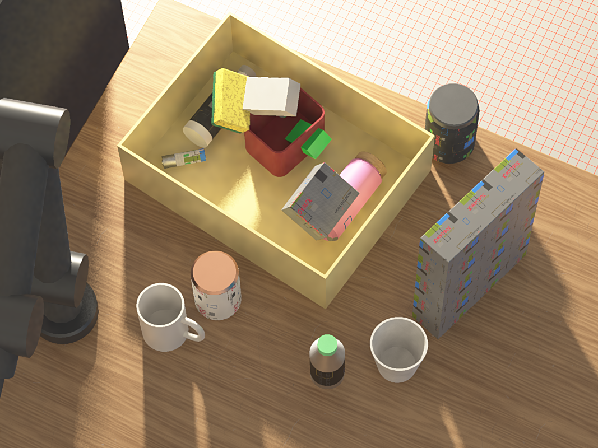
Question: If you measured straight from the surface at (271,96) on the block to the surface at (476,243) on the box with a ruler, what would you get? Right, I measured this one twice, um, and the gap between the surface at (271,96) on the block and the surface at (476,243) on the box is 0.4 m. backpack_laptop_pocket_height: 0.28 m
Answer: 0.4 m

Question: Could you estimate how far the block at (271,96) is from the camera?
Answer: approximately 2.7 m

